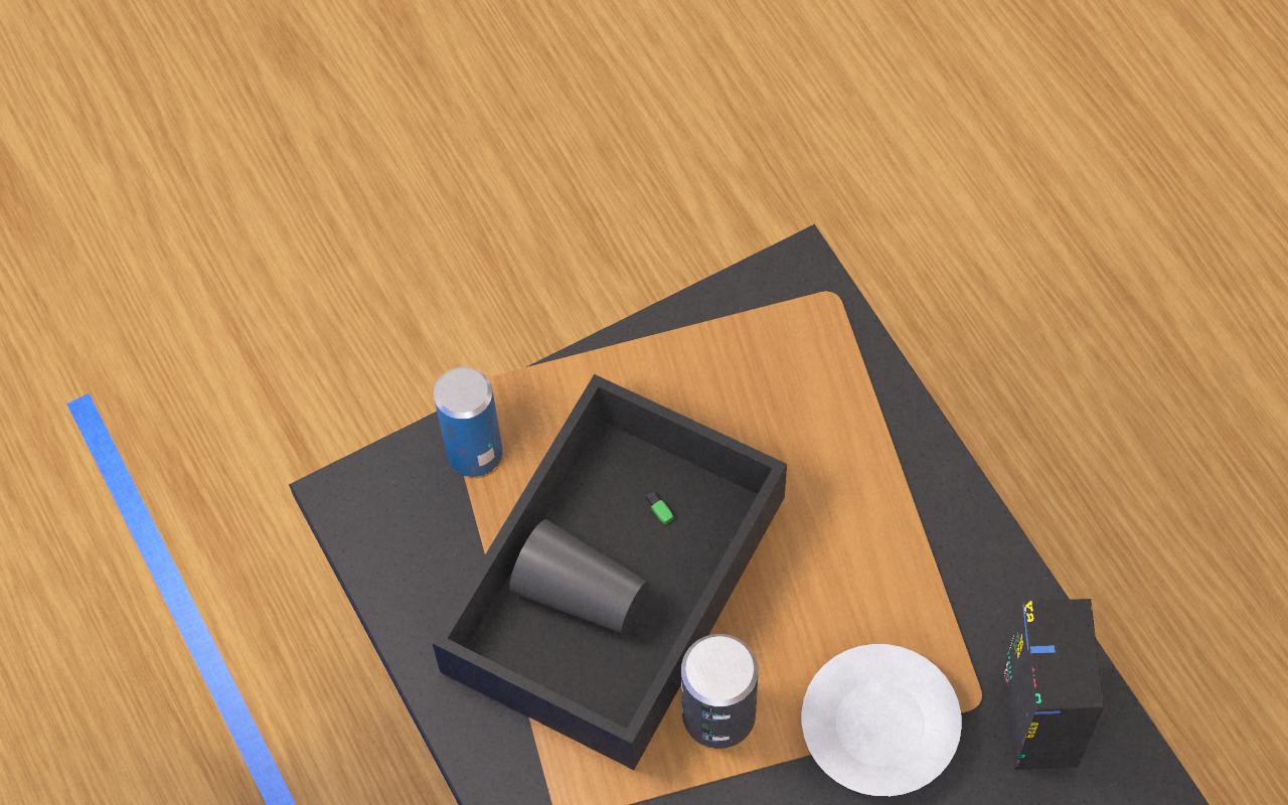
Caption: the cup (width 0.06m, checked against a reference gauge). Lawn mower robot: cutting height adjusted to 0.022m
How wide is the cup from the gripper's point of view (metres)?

0.06m

